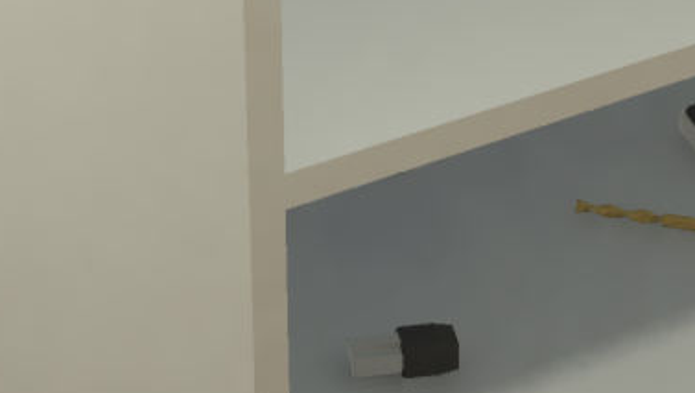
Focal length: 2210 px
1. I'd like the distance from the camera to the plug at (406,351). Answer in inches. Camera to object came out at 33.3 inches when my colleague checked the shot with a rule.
33.3 inches
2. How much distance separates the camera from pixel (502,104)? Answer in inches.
24.7 inches
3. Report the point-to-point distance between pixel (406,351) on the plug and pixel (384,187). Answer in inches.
5.9 inches
